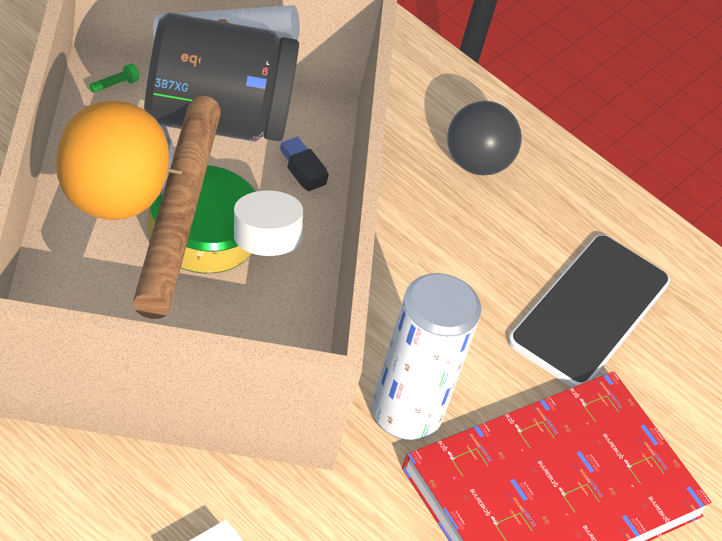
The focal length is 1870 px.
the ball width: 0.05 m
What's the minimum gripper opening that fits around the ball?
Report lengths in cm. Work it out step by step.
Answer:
Actual size = 5.0 cm (as stated)
So the width is 5.0 cm.
